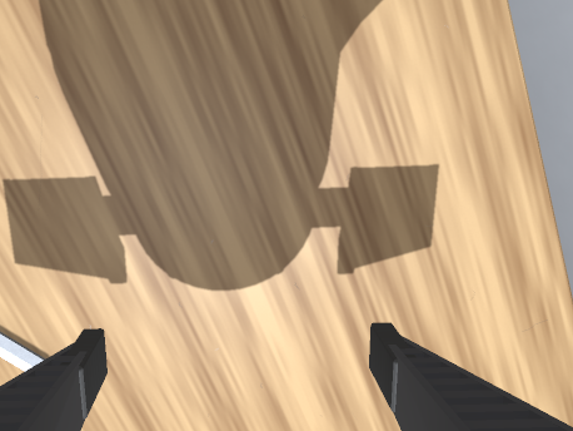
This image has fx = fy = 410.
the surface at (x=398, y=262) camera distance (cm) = 17.6
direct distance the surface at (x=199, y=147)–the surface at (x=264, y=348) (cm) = 9
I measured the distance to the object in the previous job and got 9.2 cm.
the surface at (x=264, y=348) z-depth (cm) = 17.9
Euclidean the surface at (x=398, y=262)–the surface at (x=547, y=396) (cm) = 10.1
